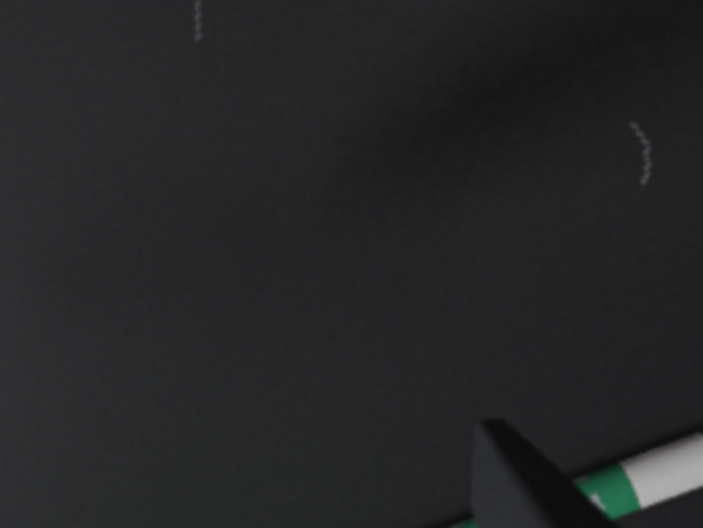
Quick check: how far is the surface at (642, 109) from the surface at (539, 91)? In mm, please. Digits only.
18

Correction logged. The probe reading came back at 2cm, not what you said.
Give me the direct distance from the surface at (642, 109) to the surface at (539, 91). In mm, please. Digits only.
20

